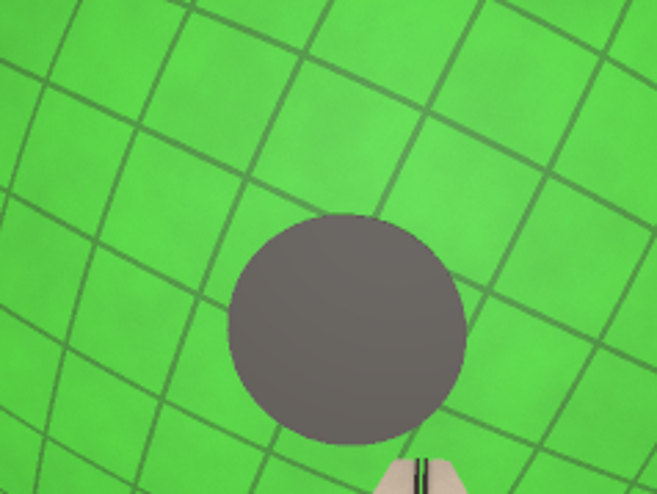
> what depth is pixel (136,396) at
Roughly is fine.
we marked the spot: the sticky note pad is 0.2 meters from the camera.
about 0.24 meters
